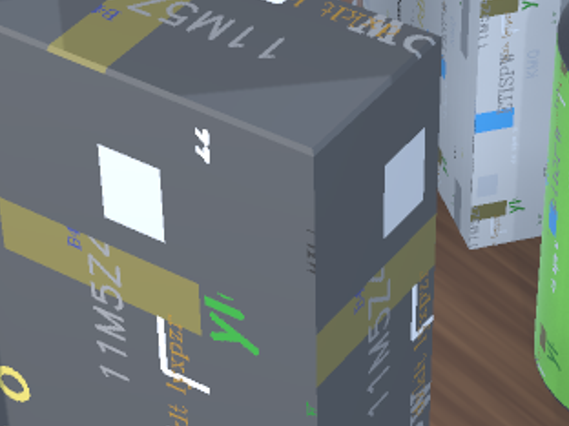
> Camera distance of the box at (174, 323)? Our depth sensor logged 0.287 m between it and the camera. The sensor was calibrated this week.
0.287 m.
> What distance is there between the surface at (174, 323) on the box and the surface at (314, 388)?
~0.022 m.
